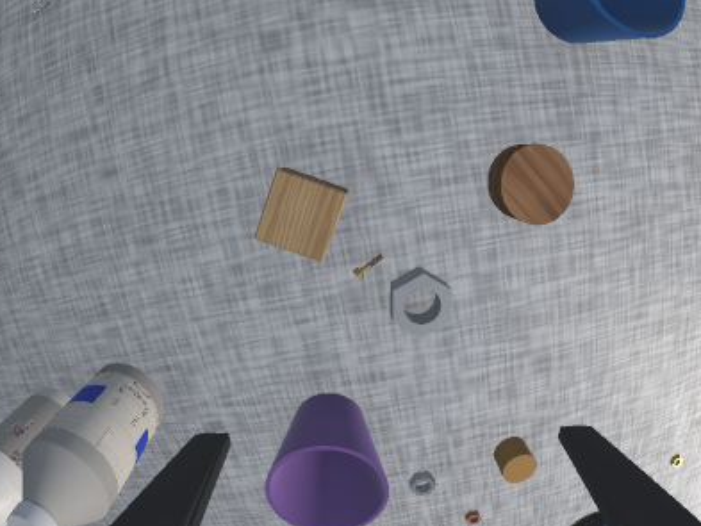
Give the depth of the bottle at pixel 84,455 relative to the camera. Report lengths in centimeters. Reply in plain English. The camera sees the bottle at pixel 84,455 at a depth of 21.4cm.
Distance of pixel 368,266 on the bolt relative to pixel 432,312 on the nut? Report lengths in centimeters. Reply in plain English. Straight-line distance, pixel 432,312 on the nut to pixel 368,266 on the bolt: 5.4cm.
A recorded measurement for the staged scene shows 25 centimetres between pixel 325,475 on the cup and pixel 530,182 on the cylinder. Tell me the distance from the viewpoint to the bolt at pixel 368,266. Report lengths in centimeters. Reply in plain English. The camera depth at the bolt at pixel 368,266 is 29.3cm.
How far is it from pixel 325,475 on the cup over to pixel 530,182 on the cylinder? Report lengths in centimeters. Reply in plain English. In the real scene, pixel 325,475 on the cup and pixel 530,182 on the cylinder are separated by 25cm, point to point.
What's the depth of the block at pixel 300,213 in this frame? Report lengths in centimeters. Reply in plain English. The distance between the lens and the block at pixel 300,213 is 24.8cm.
